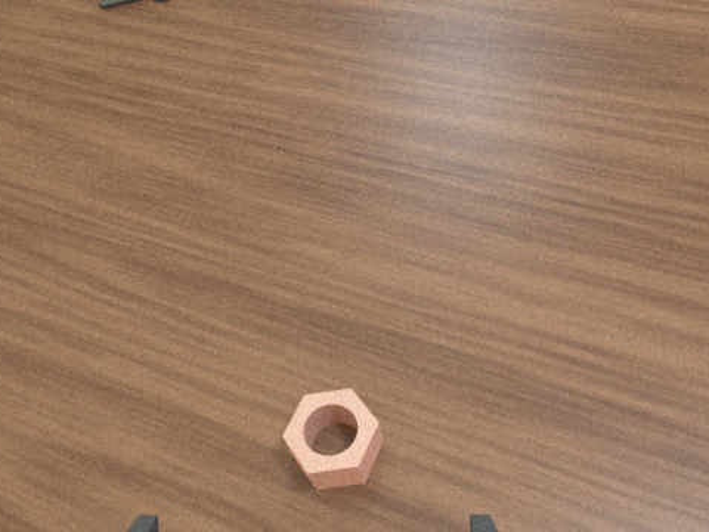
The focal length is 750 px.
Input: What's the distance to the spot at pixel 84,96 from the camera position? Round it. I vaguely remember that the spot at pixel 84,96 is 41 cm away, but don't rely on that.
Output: 37 cm.
